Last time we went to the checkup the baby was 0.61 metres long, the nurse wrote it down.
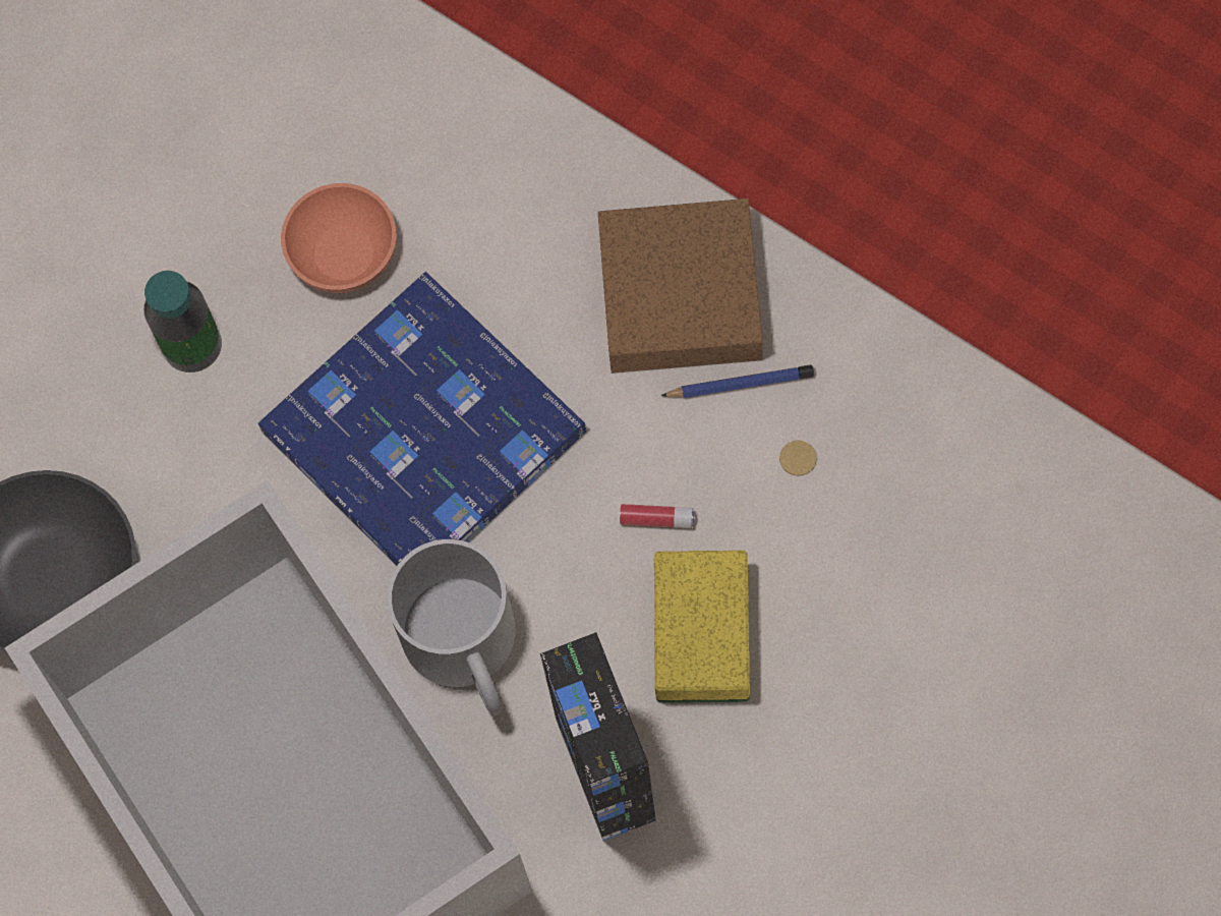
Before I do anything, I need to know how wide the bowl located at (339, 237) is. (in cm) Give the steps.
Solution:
Distance from the camera: about 213.4 cm
Edges: (281, 238), (395, 238)
Apparent span = 395 - 281 = 114 px
Focal length: about 3020 px
Actual span = distance from the camera * apparent span / focal length = 213.4 * 114 / 3020 = 8.1 cm
